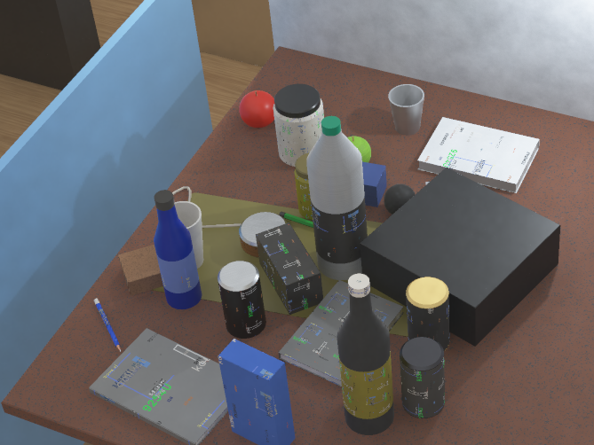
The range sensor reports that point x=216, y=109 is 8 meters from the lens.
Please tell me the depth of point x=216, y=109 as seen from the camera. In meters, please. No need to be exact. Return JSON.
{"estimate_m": 8}
